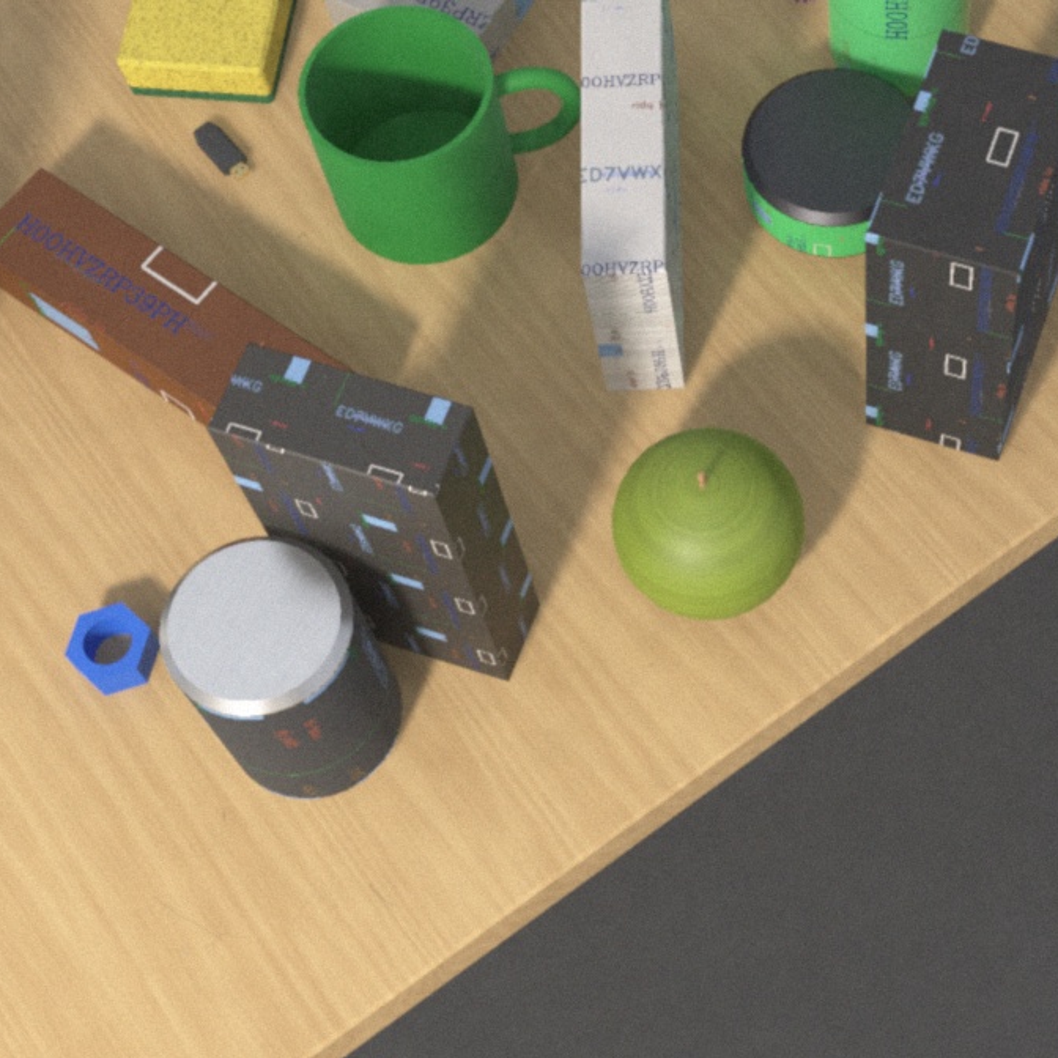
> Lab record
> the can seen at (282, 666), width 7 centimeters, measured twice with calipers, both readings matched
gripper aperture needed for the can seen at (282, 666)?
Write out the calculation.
Physical span = 7.0 cm (as stated)
There's nothing to calculate: the width is 7.0 cm.
